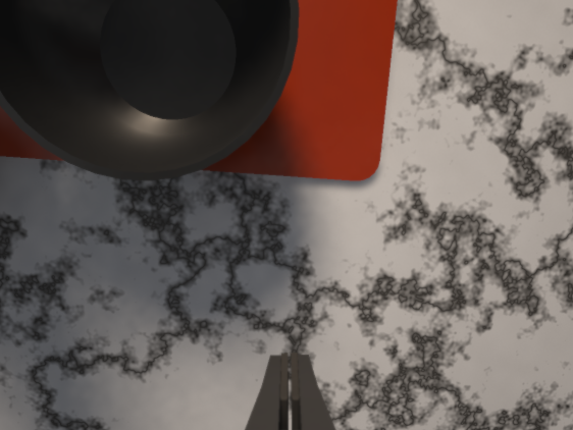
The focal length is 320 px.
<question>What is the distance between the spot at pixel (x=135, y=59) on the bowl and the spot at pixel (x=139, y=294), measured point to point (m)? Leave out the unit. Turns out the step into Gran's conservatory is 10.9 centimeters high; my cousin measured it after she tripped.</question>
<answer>0.114</answer>
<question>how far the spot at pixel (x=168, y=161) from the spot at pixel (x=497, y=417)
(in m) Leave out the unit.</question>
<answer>0.224</answer>
